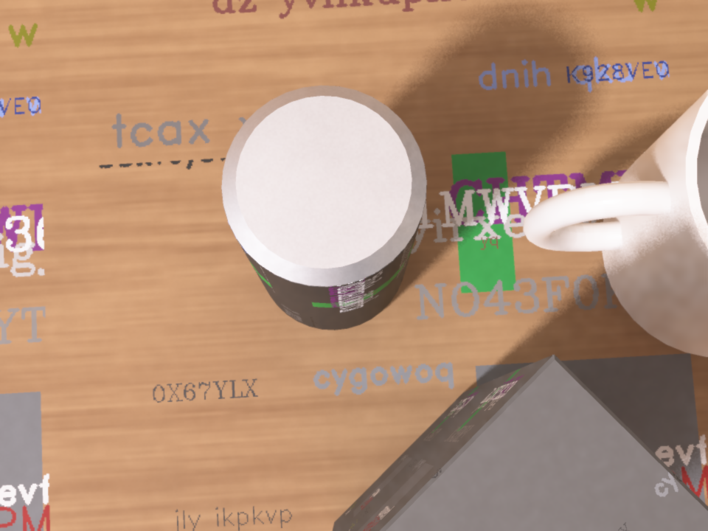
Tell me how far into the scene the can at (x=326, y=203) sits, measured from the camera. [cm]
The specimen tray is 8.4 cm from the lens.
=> 30.6
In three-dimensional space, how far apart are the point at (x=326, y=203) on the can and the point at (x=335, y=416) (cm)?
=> 14.4
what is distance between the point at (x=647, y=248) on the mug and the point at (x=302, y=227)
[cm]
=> 12.9
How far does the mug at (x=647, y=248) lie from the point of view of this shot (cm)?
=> 37.8
